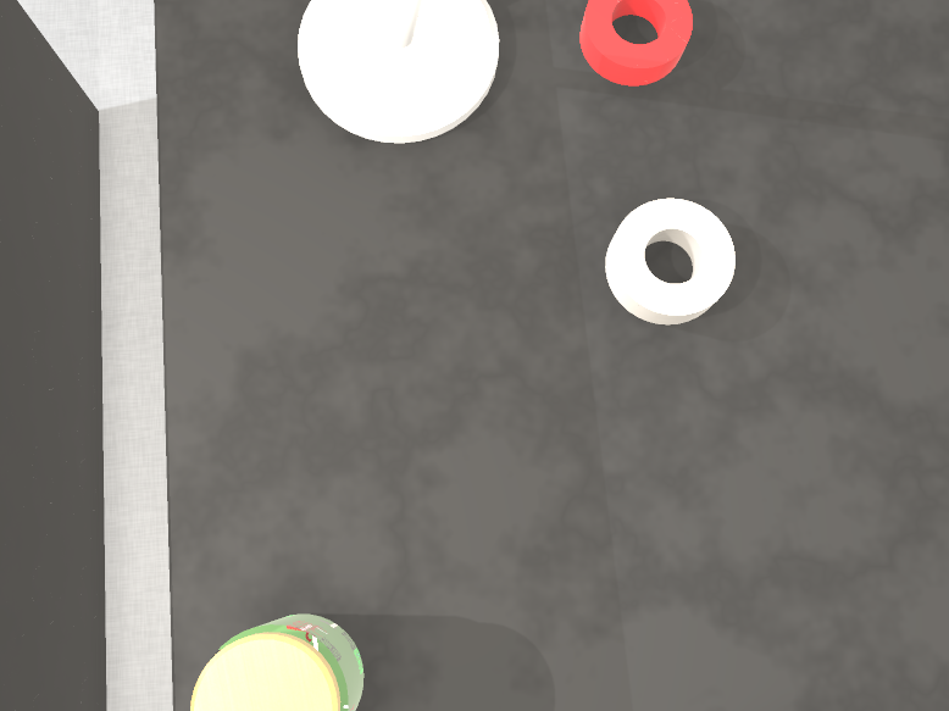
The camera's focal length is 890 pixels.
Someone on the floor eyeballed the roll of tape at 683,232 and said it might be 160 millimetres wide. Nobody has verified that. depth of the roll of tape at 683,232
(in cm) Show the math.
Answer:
Actual size ≈ 7.2 cm
Opposite edges: (623, 306), (714, 216)
Apparent size = sqrt((714 - 623)^2 + (306 - 216)^2) = 128 px
Distance = focal length * actual size / apparent size = 890 * 7.2 / 128 = 50.1 cm
